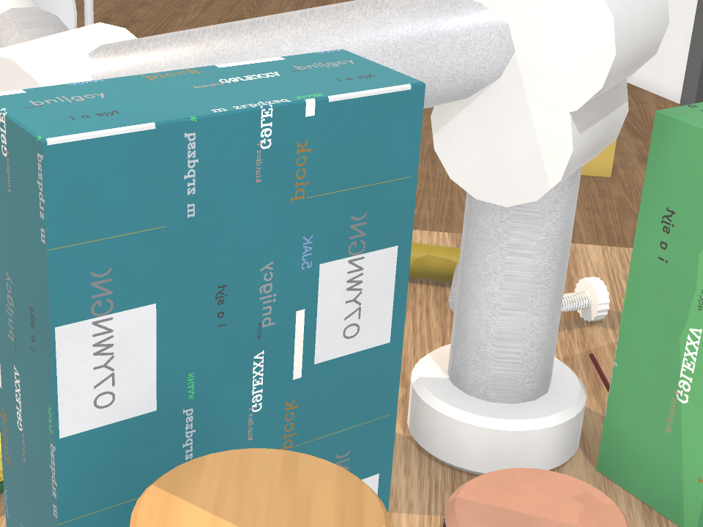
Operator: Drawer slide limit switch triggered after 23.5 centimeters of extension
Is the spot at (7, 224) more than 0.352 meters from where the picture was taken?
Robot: Yep.
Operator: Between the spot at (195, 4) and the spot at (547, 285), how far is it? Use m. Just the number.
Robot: 4.299
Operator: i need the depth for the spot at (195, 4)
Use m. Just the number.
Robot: 4.752
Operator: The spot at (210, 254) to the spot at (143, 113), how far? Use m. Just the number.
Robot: 0.056
